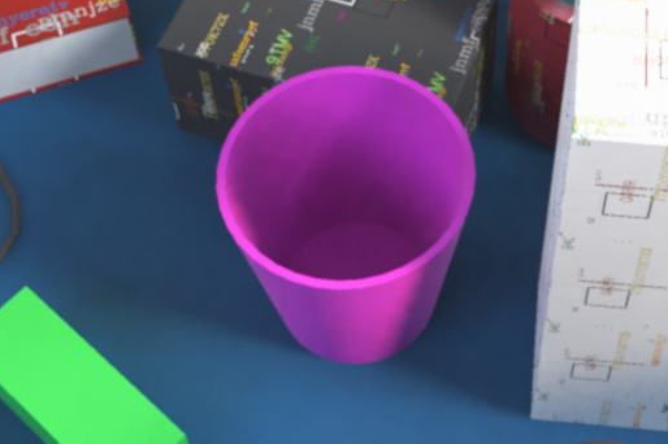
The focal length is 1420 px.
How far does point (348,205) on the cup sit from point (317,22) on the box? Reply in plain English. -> That's roughly 3 inches.
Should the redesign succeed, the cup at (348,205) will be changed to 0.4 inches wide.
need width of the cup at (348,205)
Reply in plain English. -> Around 3.5 inches, I'd say.
